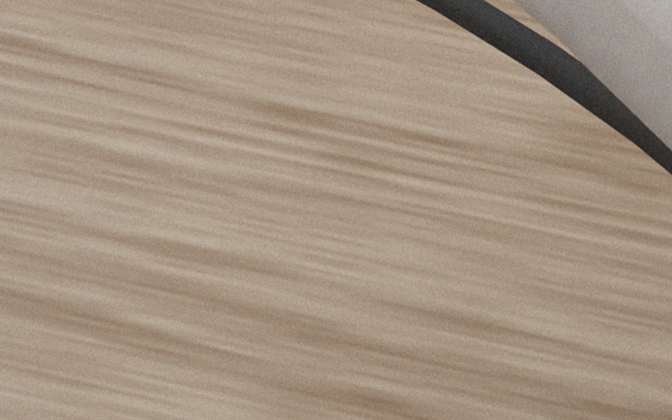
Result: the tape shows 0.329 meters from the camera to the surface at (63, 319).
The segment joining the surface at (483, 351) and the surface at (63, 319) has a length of 0.08 meters.
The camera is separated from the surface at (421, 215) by 0.337 meters.
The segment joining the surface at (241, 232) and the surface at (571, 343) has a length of 0.067 meters.
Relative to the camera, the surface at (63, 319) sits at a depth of 0.329 meters.
